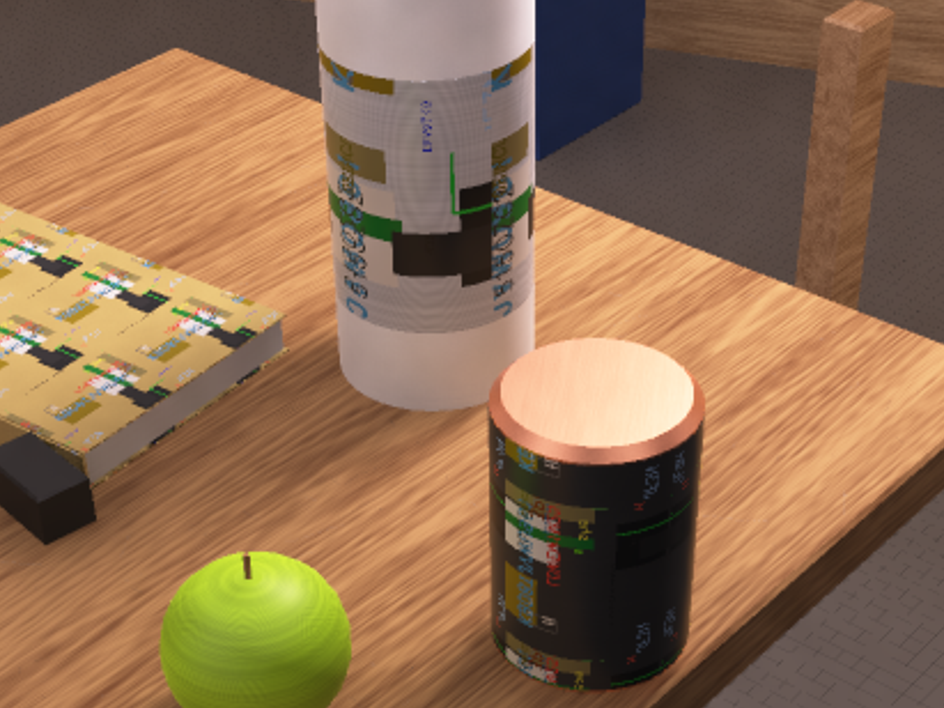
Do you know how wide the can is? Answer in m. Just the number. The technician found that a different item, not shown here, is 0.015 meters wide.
0.071
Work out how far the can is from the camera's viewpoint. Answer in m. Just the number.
0.647
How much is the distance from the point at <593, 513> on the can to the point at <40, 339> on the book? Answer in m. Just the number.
0.326
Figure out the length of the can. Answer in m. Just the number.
0.126
